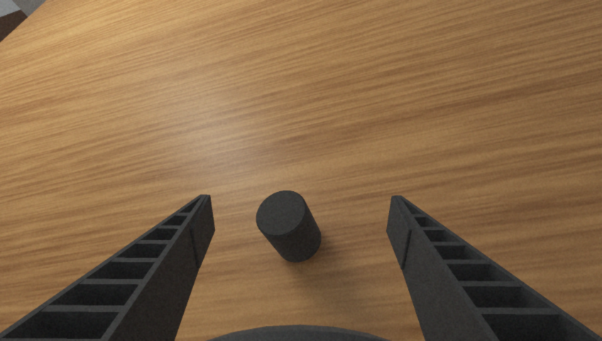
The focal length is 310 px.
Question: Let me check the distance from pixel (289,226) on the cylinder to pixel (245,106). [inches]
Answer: 6 inches

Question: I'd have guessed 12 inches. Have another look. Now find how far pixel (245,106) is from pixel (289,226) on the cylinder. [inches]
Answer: 6 inches

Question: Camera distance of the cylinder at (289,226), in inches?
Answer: 6 inches

